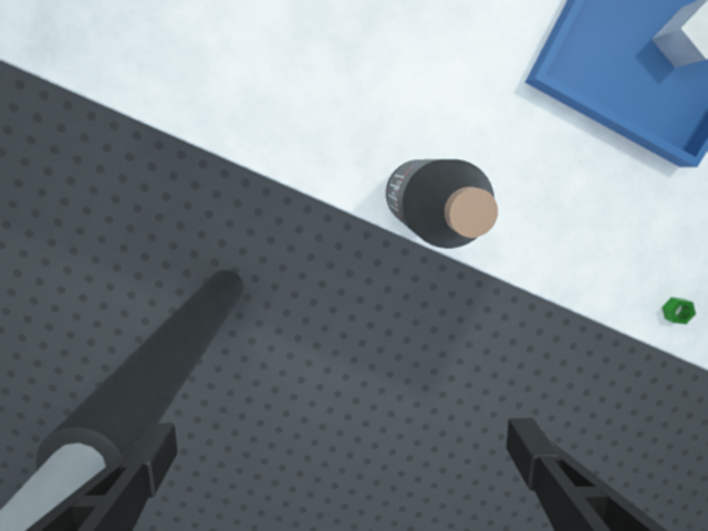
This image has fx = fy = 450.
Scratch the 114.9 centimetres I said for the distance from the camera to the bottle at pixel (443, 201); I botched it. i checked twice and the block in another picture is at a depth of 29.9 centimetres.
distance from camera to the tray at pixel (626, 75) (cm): 43.2
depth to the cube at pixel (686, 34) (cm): 39.1
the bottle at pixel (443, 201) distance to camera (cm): 29.4
